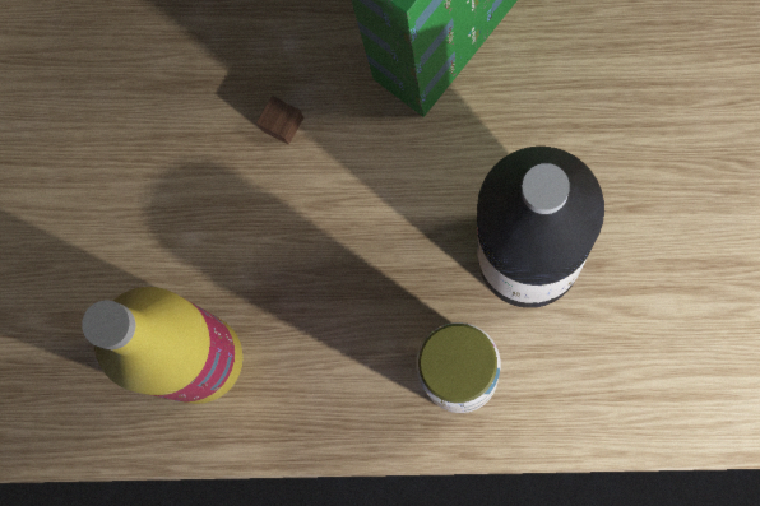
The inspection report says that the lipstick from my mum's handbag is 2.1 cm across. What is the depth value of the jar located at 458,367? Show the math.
True size ≈ 6.2 cm
Edge pixels: (416, 367), (500, 367)
Size in pixels = 500 − 416 = 84 px
Focal length ≈ 1440 px
Distance = focal length × true size / size in pixels = 1440 × 6.2 / 84 = 106.3 cm
